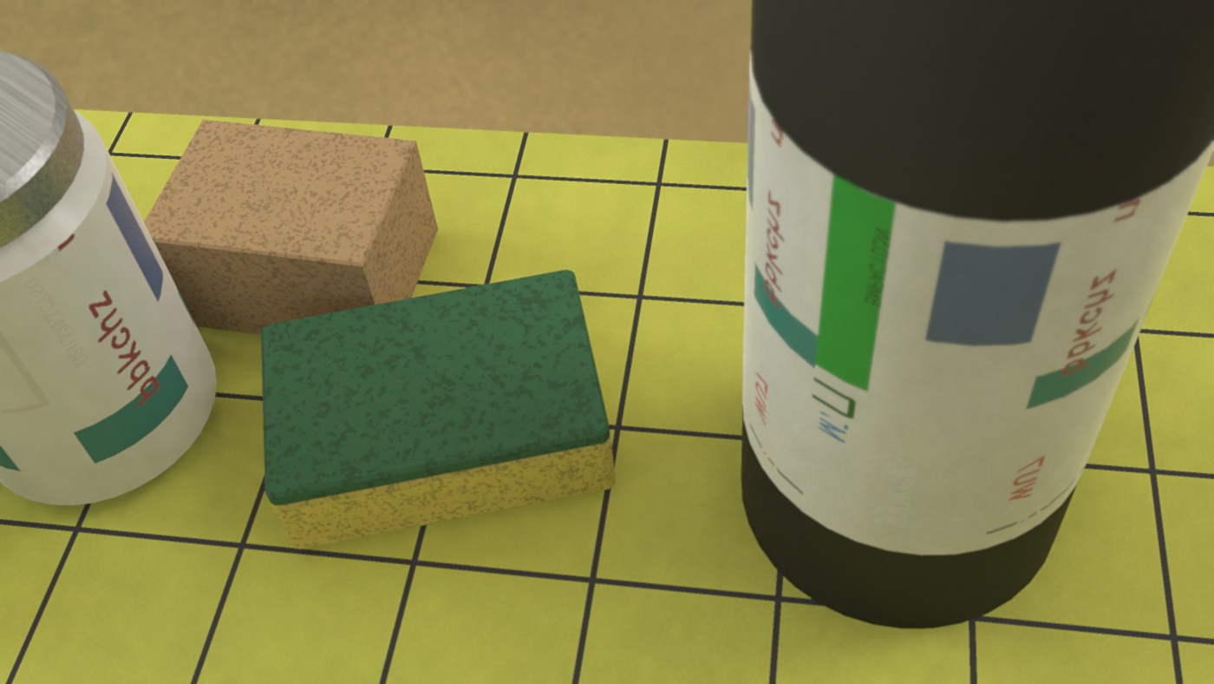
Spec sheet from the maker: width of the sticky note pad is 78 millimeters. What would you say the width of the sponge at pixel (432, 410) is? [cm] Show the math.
Depth ≈ 37.4 cm
Edge pixels: (406, 299), (448, 519)
Apparent size = √((448 − 406)² + (519 − 299)²) = 224 px
Focal length ≈ 1310 px
True size = depth × apparent size / focal length = 37.4 × 224 / 1310 = 6.4 cm
